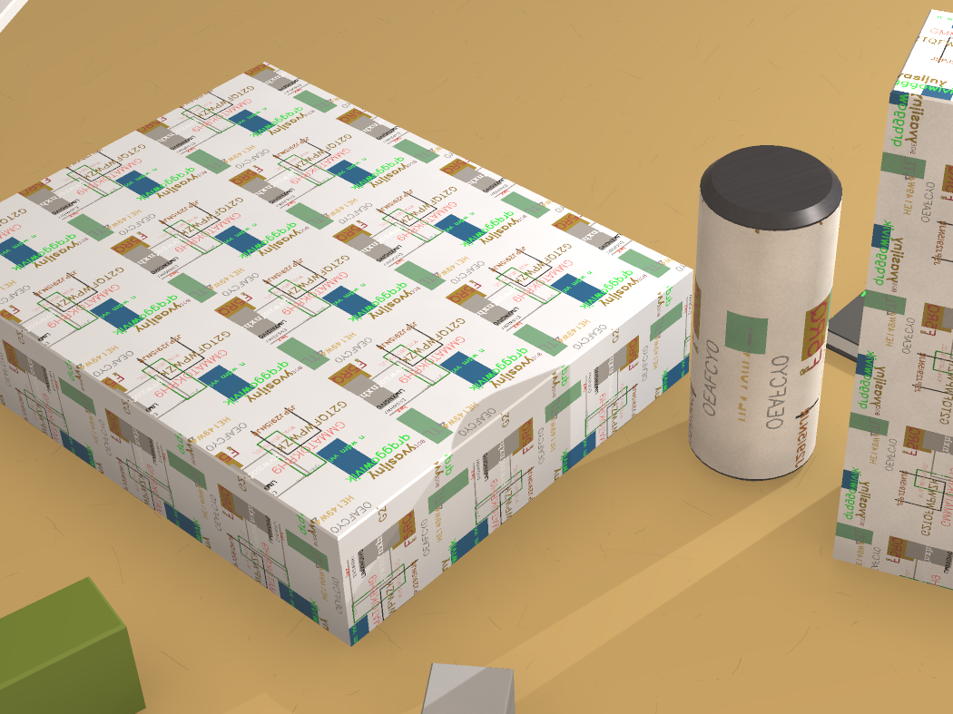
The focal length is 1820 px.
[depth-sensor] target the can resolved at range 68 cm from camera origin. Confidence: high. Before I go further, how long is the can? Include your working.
Distance from the camera ~ 68.0 cm, as given
Opposite edges: (756, 480), (773, 145)
Apparent size = sqrt((773 - 756)**2 + (480 - 145)**2) = 335 px
True size = distance from the camera * apparent size / focal length = 68.0 * 335 / 1820 = 12.5 cm
